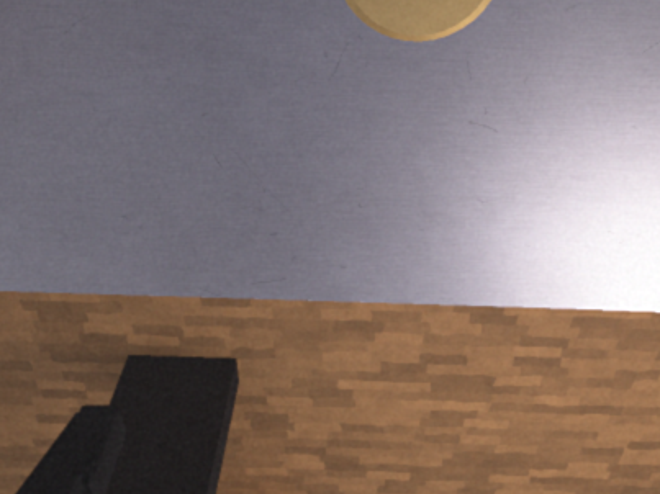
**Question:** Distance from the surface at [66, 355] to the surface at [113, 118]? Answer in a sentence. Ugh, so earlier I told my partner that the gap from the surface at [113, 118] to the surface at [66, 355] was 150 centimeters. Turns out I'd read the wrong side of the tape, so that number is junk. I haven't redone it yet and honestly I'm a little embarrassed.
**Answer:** The vector from the surface at [113, 118] to the surface at [66, 355] has a length of 156.5 centimeters.

